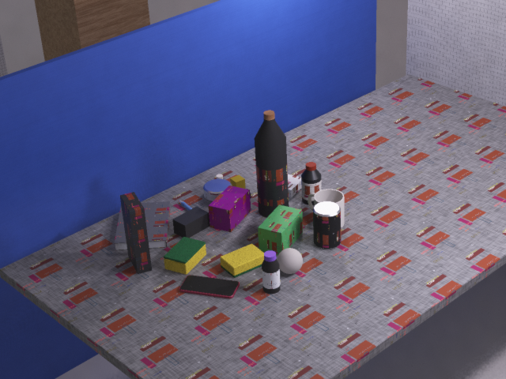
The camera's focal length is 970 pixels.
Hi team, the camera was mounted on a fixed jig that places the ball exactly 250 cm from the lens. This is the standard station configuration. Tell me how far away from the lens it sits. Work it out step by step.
Depth: about 250.0 cm (given)
There's nothing to calculate: the depth is 250.0 cm.
